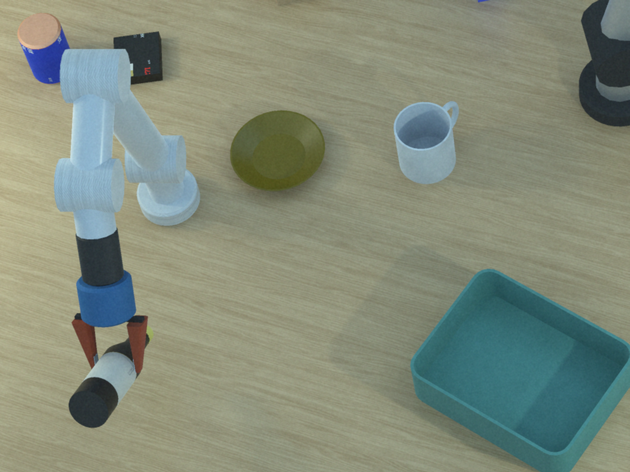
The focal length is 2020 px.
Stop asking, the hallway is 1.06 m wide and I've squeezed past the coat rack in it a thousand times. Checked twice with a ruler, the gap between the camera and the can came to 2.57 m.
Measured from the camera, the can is 2.57 m away.
